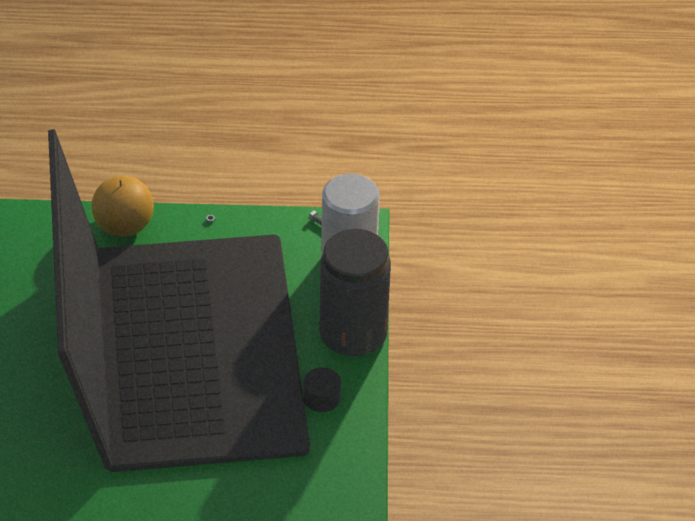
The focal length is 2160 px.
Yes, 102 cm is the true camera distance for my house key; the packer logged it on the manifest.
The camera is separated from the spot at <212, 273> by 253 cm.
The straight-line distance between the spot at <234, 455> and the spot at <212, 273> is 27 cm.
